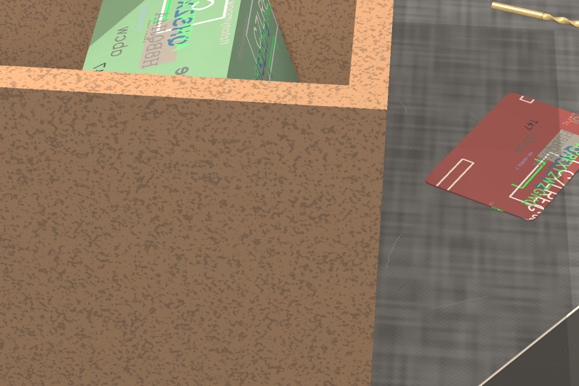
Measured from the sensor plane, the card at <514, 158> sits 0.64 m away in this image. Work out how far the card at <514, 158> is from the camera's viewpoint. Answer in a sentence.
It's 0.64 m away.
